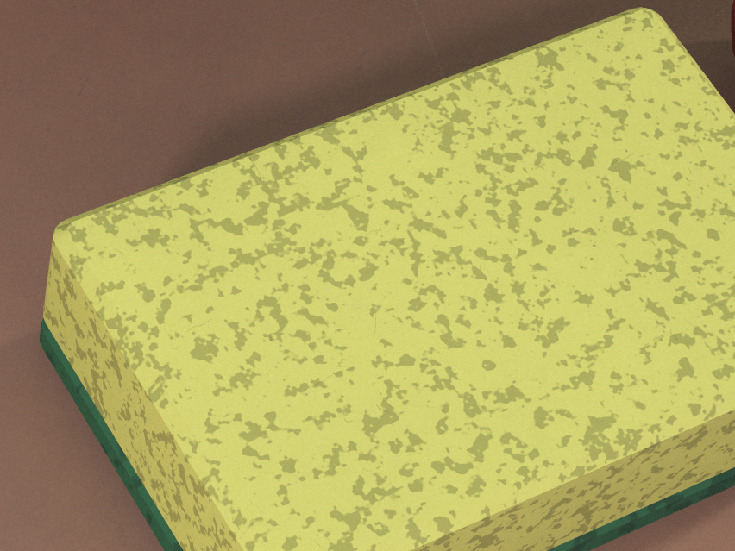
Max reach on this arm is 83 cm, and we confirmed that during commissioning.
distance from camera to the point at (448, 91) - 52.9 cm
